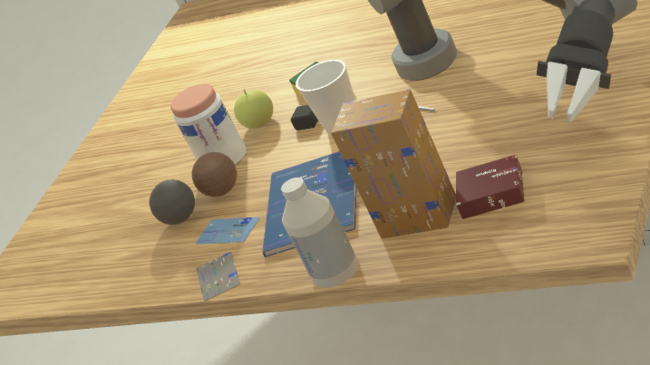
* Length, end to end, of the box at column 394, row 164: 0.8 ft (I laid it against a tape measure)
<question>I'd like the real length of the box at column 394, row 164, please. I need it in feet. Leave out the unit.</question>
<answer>0.8</answer>
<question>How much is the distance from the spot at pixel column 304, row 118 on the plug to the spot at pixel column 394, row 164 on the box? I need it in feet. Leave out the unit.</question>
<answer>1.7</answer>
